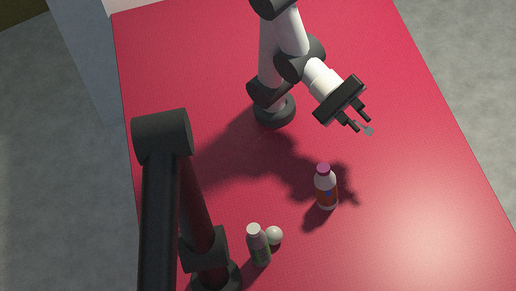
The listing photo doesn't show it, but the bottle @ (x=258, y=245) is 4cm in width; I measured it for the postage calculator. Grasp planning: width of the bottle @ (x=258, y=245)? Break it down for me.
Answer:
Physical span ≈ 4.0 cm, as given
There's nothing to calculate: the width is 4.0 cm.
